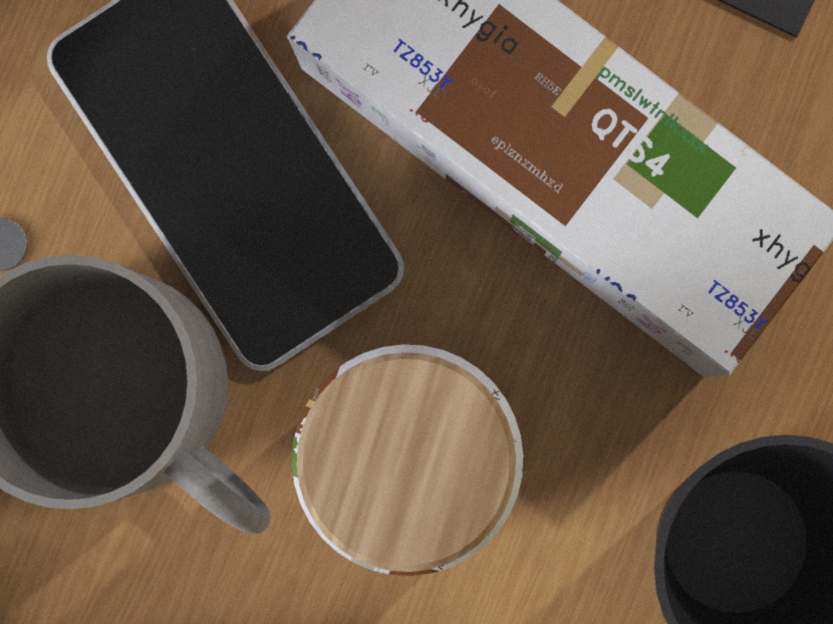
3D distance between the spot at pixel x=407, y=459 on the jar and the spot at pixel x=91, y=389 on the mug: 18.5 cm
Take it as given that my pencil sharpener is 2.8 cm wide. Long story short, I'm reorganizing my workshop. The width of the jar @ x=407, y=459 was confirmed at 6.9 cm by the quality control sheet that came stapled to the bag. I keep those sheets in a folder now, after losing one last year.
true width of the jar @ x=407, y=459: 6.9 cm
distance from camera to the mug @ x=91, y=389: 73.6 cm
